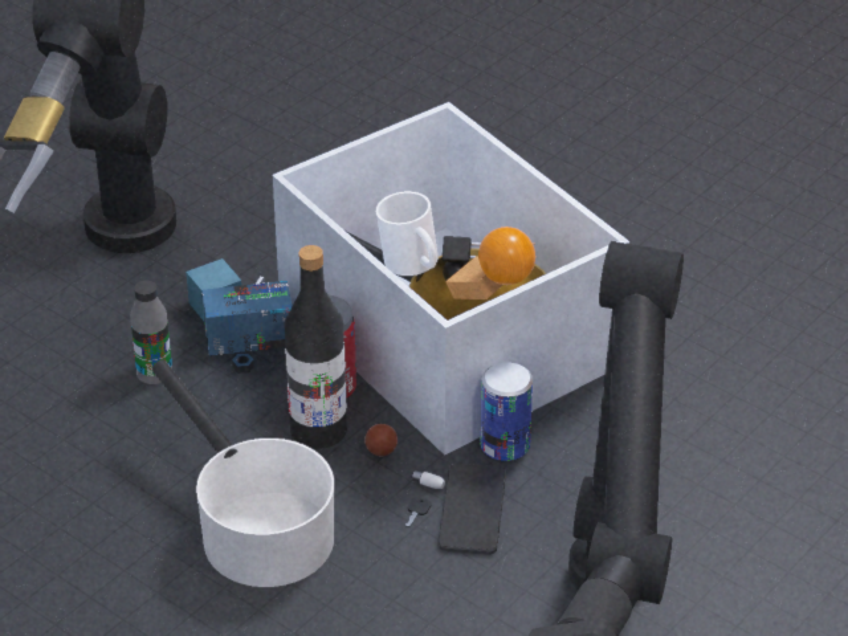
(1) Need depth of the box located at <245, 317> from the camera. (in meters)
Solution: 2.98 meters
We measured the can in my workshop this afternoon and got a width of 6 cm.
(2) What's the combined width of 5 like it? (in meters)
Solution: 0.3 meters
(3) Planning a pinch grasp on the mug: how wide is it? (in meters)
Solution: 0.07 meters
